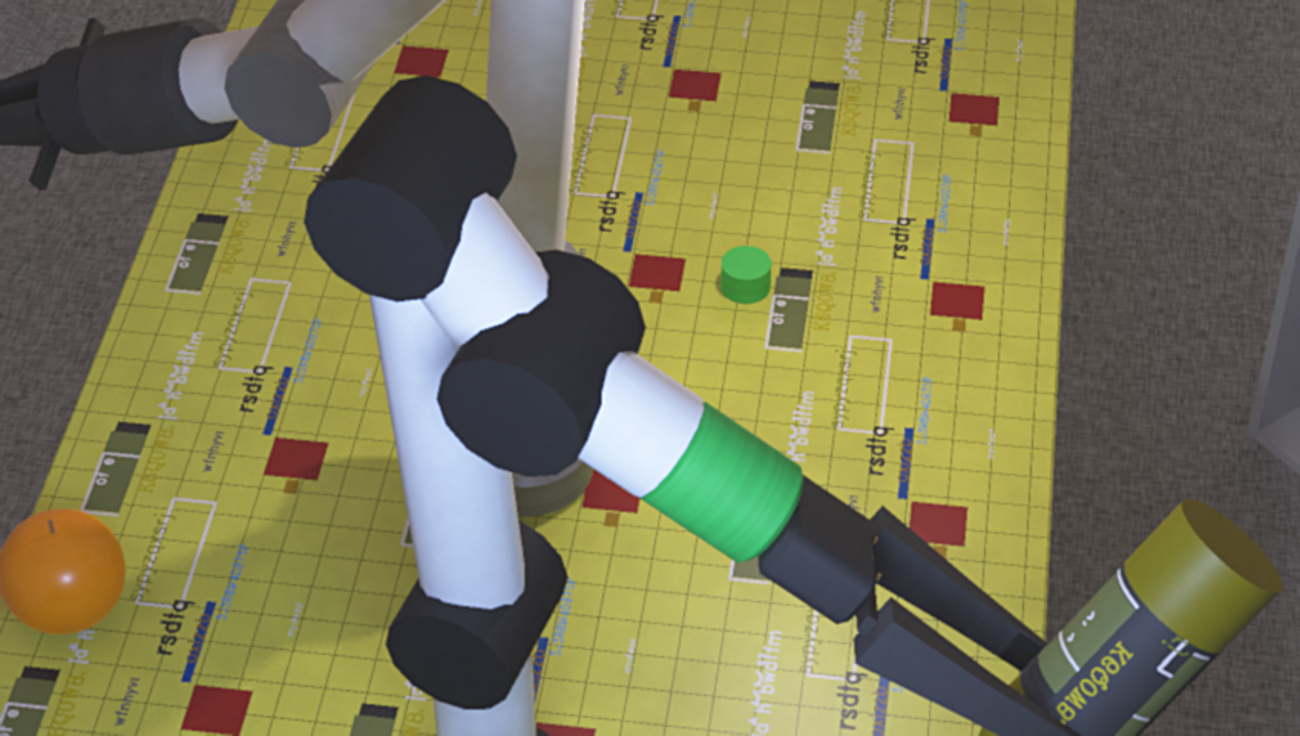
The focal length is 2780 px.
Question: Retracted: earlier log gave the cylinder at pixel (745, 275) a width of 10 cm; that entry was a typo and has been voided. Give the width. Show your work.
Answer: Depth ≈ 184.0 cm
Opposite edges: (721, 274), (770, 274)
Size in pixels = 770 - 721 = 49 px
True size = depth * size in pixels / focal length = 184.0 * 49 / 2780 = 3.2 cm
